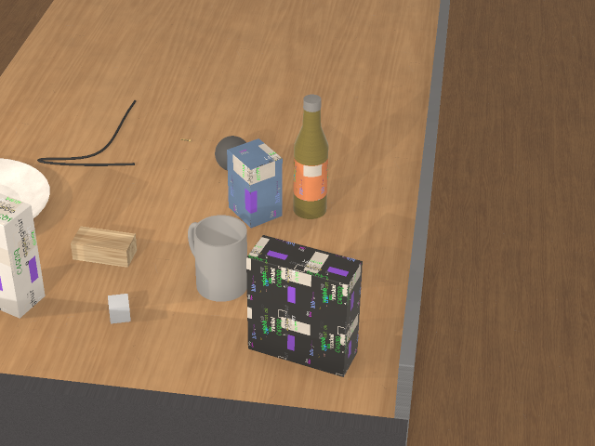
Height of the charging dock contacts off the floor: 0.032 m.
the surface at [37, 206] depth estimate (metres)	2.09
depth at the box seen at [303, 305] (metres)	1.73
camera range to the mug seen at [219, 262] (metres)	1.87
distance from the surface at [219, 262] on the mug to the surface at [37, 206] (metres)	0.41
